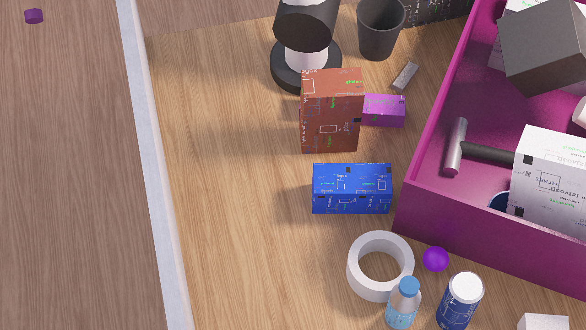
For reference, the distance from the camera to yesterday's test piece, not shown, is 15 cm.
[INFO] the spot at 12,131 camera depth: 249 cm
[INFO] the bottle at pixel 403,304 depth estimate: 128 cm
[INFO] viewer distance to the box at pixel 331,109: 142 cm
